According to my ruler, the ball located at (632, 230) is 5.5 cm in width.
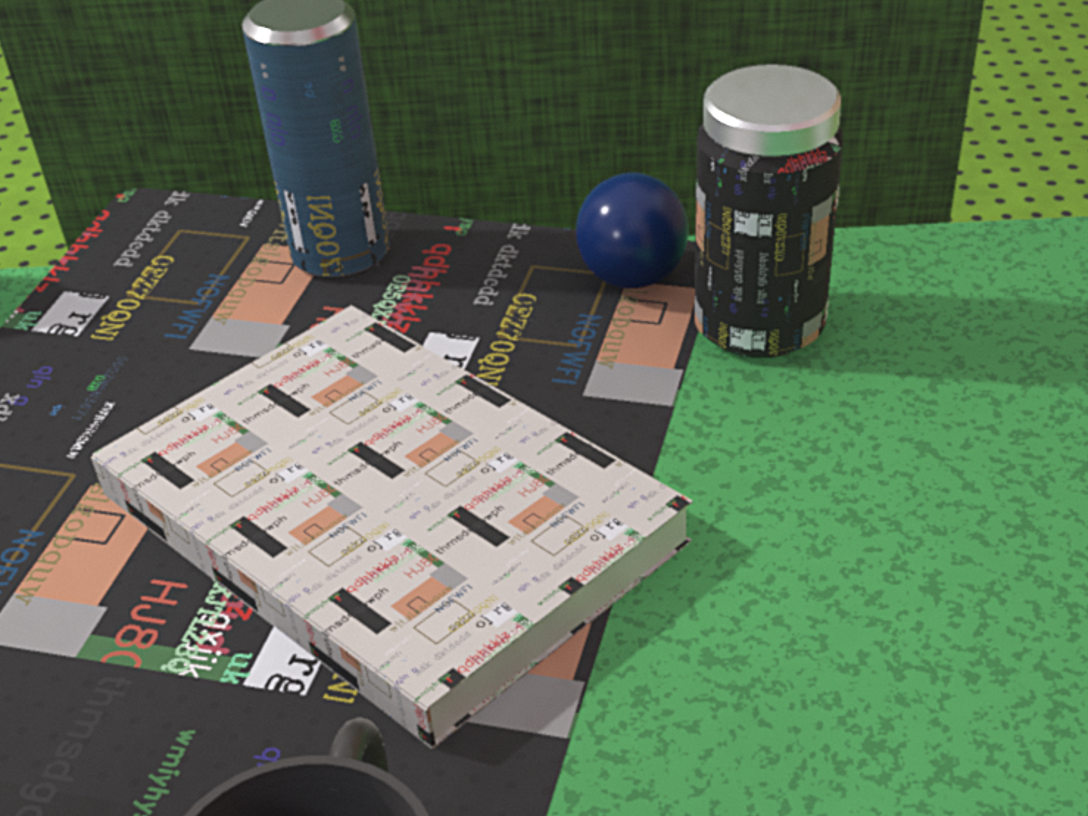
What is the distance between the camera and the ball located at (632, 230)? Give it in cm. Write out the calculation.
Actual size ≈ 5.5 cm, as given
Opposite edges: (591, 271), (672, 190)
Apparent size = √((672 − 591)² + (271 − 190)²) = 115 px
Focal length ≈ 1460 px
Depth = focal length × actual size / apparent size = 1460 × 5.5 / 115 = 69.8 cm
